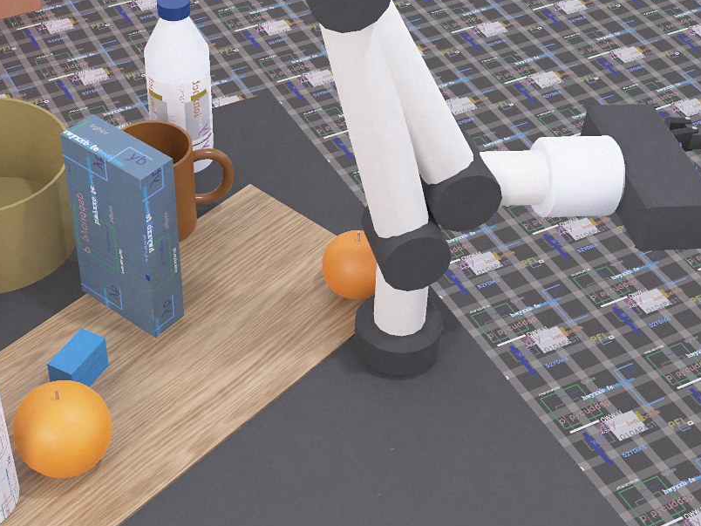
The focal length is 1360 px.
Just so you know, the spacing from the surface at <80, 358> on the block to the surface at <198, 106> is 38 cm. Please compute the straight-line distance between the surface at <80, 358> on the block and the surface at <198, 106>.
Using the given value, 38 cm.

